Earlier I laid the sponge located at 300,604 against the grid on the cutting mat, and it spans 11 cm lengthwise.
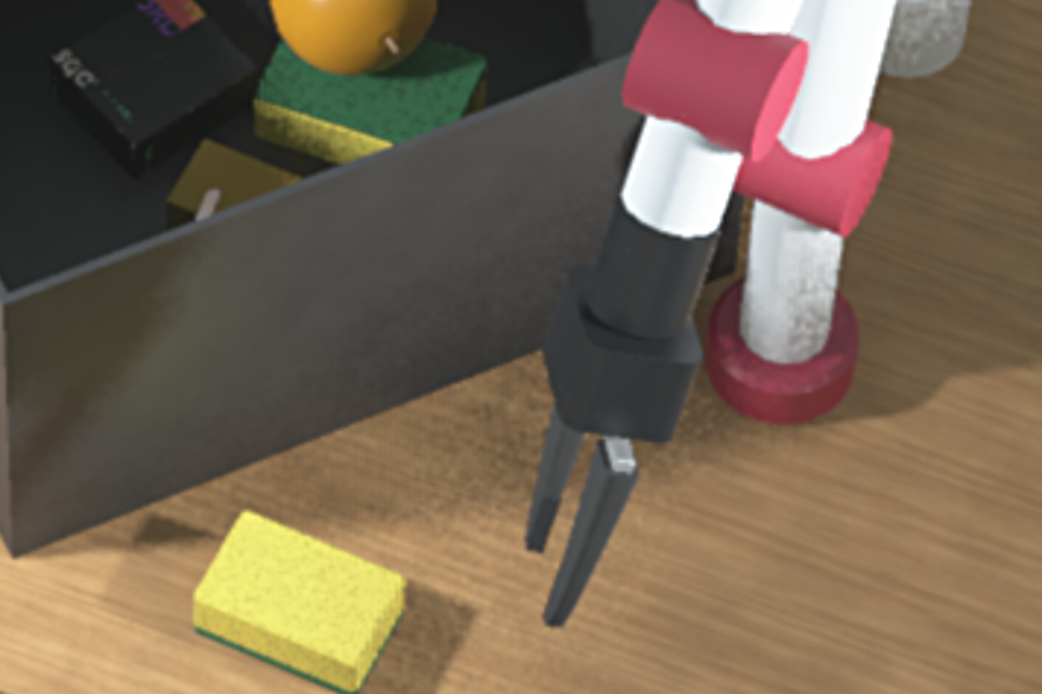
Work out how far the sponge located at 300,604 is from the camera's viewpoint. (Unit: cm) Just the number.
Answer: 375
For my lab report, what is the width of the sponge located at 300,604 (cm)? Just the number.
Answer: 8
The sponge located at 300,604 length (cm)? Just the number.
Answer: 11
